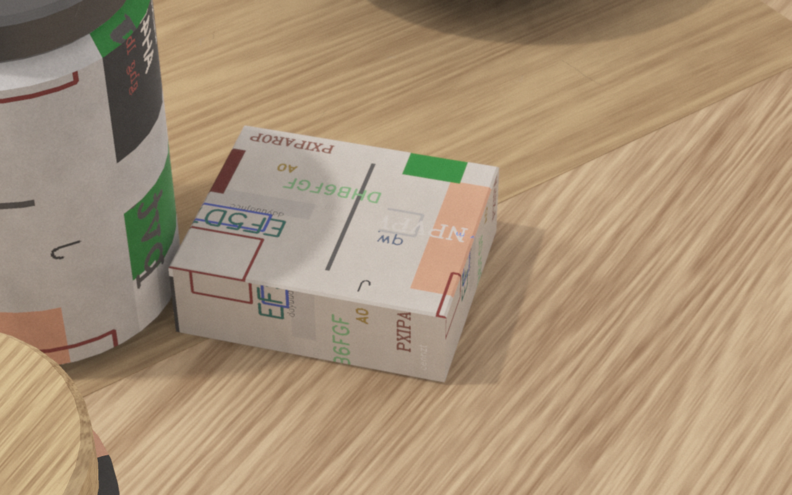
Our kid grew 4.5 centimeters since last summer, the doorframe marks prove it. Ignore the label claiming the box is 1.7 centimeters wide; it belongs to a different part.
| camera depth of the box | 56.5 centimeters |
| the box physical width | 9.4 centimeters |
